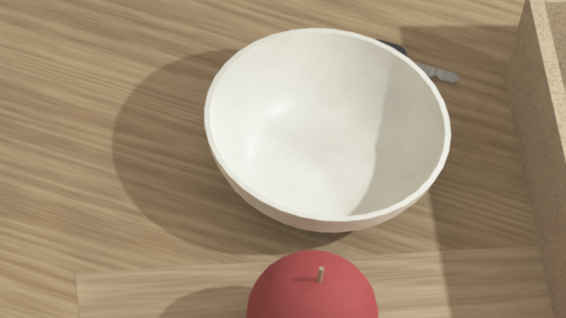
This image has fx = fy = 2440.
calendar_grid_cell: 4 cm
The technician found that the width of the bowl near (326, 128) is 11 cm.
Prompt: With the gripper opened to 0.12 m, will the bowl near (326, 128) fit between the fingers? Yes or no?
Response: yes

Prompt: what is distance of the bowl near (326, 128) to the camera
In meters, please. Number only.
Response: 1.13

